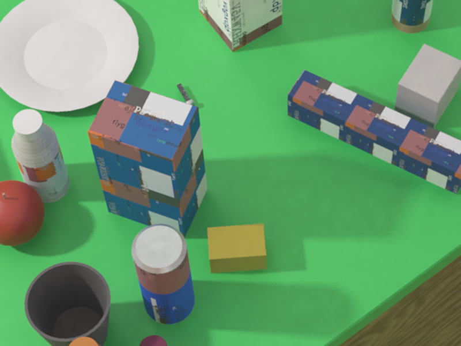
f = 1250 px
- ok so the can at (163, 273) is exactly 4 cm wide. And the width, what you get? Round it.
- 4 cm.
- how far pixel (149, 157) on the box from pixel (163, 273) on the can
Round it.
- 9 cm.
